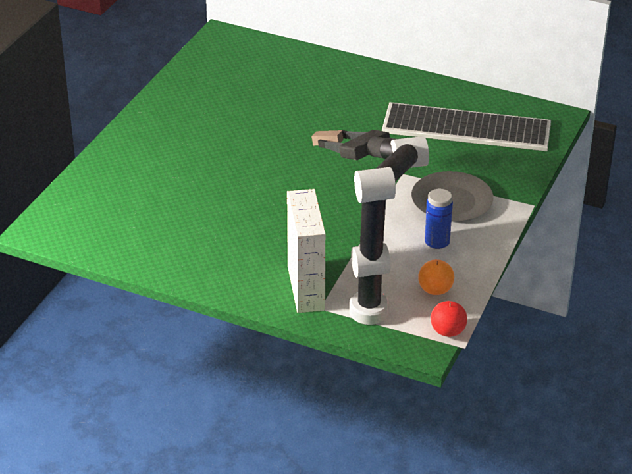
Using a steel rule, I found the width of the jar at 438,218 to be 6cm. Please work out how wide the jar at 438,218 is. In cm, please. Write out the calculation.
Actual size ~ 6.0 cm (given)
So the width is 6.0 cm.
